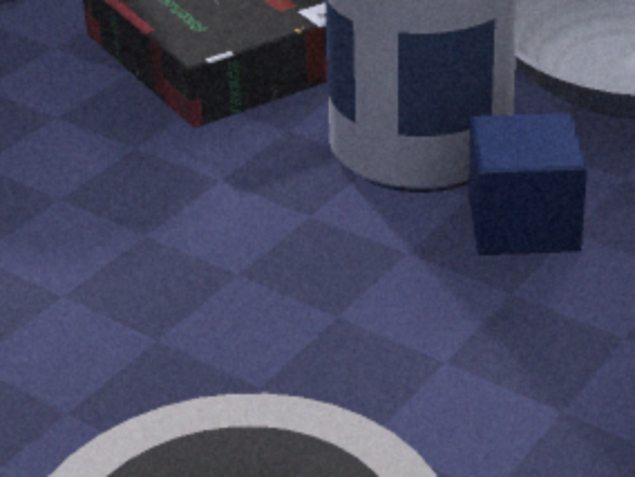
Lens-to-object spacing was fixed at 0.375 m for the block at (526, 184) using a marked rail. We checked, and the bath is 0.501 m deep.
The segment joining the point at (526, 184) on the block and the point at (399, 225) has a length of 0.04 m.
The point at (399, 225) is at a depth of 0.4 m.
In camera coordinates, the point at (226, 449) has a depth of 0.29 m.
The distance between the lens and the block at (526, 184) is 0.375 m.
